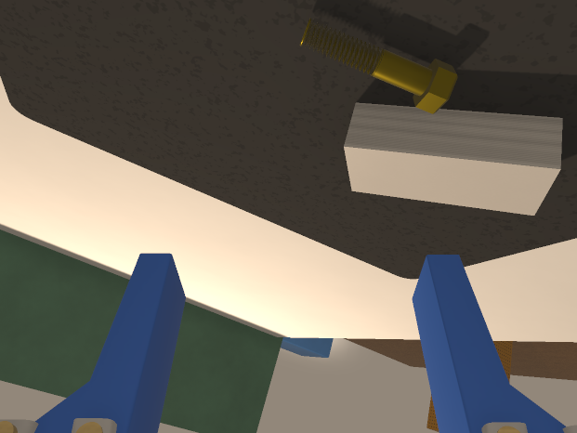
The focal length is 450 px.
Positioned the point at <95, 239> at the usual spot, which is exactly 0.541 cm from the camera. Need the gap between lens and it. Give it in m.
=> It looks closer to 0.541m, so I'd double-check that 0.541 cm.
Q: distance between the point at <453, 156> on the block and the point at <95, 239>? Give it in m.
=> Approximately 0.478m.
